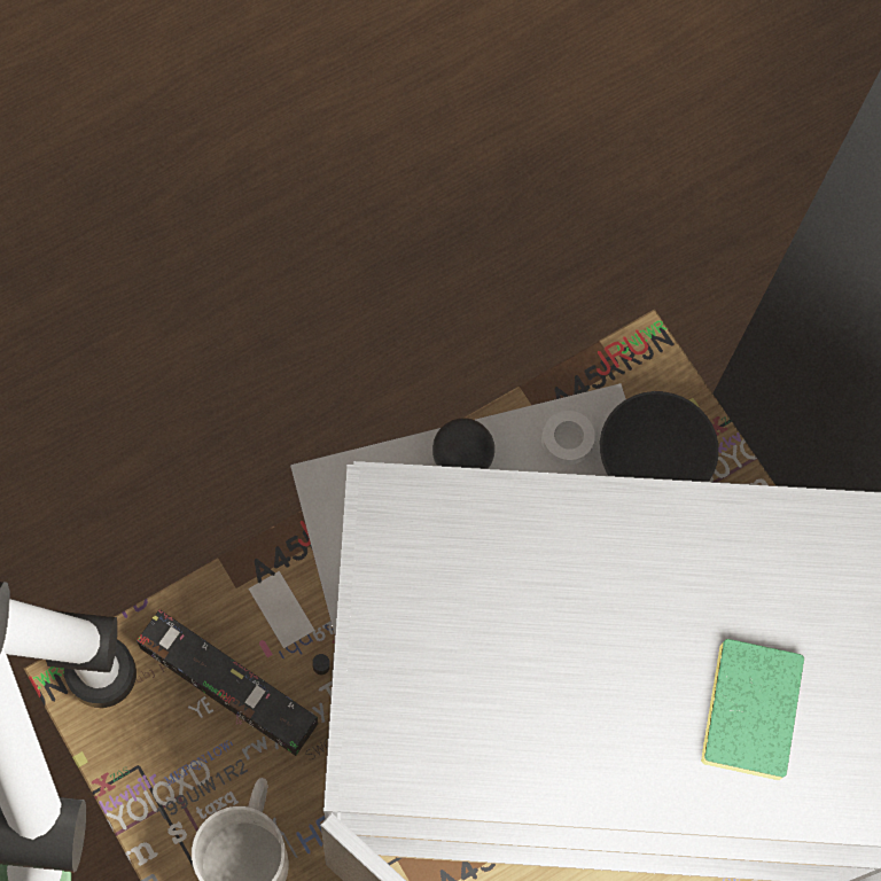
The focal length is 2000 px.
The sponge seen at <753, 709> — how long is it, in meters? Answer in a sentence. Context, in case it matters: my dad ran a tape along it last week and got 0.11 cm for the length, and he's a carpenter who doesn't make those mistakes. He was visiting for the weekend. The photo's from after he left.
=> About 0.11 m, going by the photo. Is 0.11 cm a typo?
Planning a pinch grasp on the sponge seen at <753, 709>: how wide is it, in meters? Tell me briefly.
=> Around 0.07 m across.
